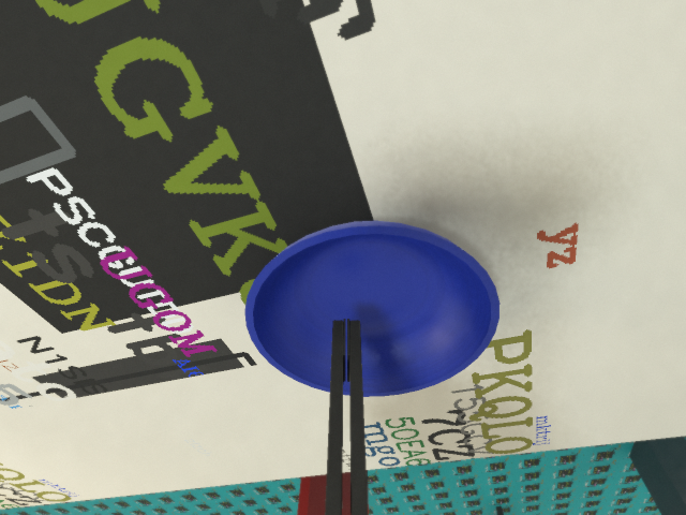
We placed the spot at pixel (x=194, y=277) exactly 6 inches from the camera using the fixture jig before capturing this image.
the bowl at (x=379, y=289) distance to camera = 5.9 inches
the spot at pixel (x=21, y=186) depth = 5 inches
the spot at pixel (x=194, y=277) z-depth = 6 inches
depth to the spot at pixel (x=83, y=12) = 3.7 inches
